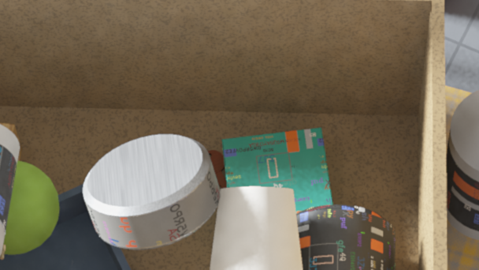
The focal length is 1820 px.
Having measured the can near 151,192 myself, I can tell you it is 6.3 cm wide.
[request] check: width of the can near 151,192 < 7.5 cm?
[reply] Yes
